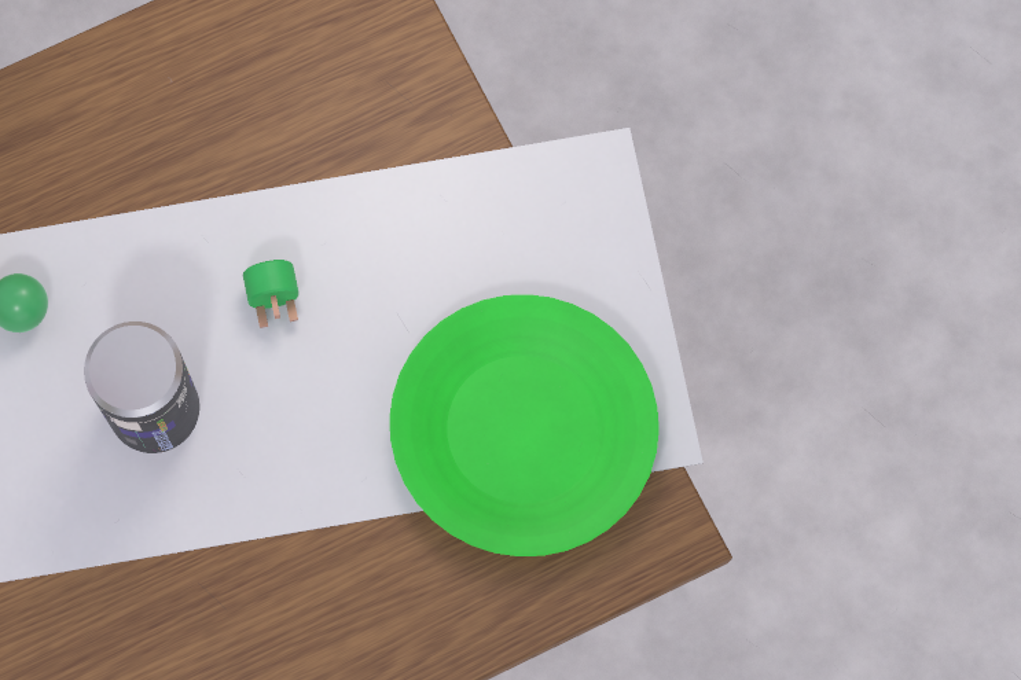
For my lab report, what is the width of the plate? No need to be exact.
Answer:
Around 19 centimeters.
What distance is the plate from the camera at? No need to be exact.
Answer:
Around 150 centimeters.
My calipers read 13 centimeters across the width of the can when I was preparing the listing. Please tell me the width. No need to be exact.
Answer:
13 centimeters.
